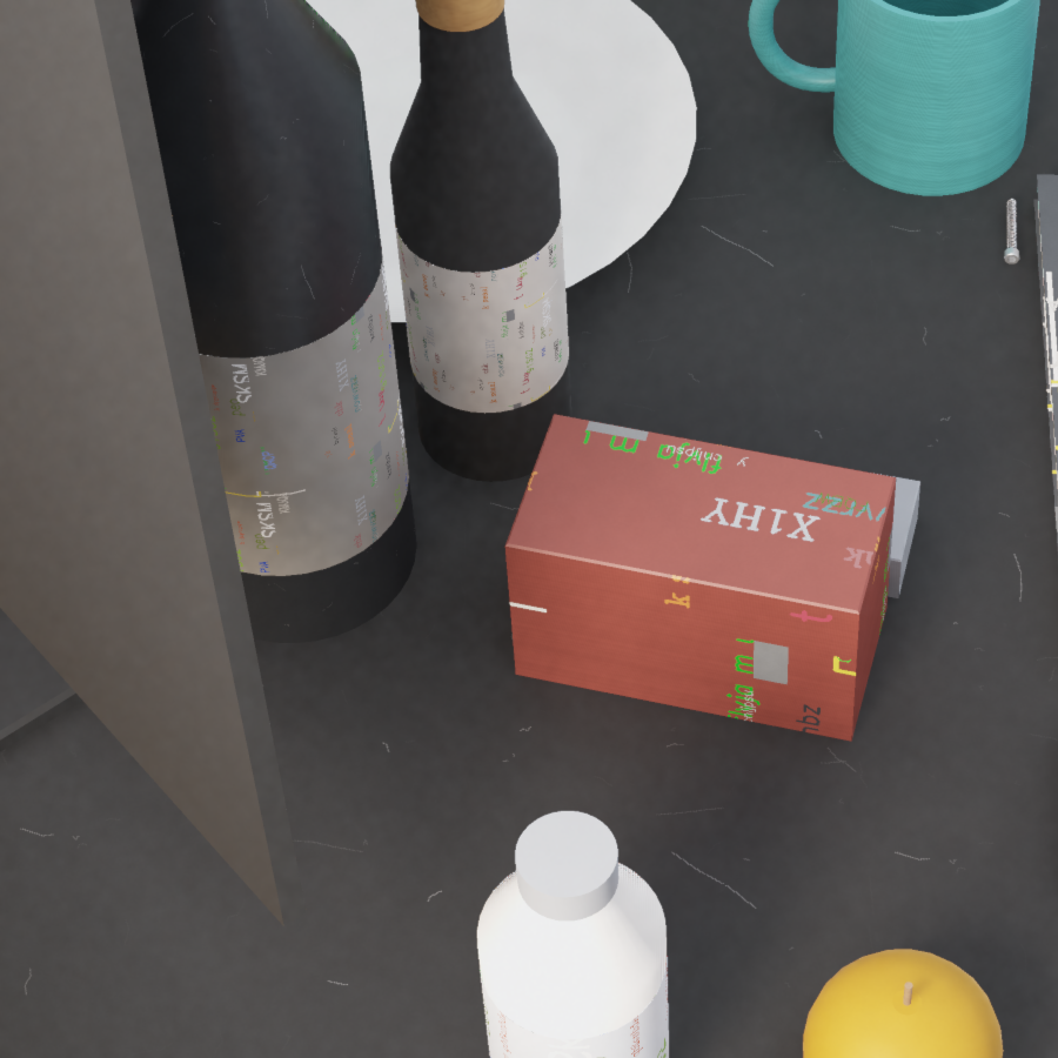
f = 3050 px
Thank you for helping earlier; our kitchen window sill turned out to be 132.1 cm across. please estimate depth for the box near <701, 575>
The depth of the box near <701, 575> is 104.1 cm.
